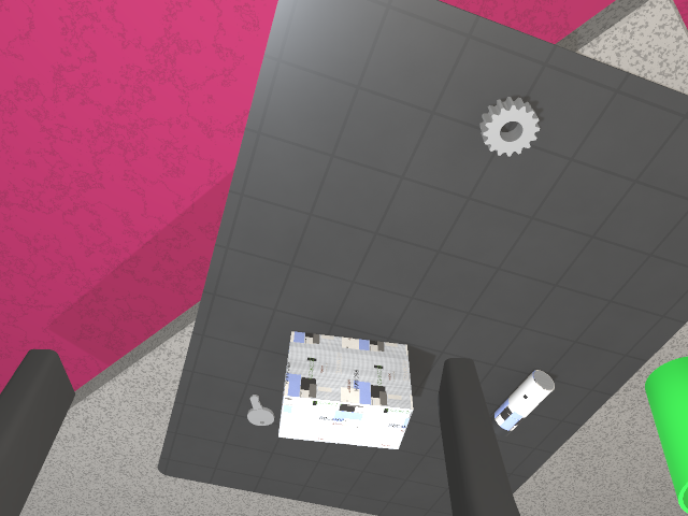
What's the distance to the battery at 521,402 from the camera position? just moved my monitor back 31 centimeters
Somewhere near 48.8 centimeters.
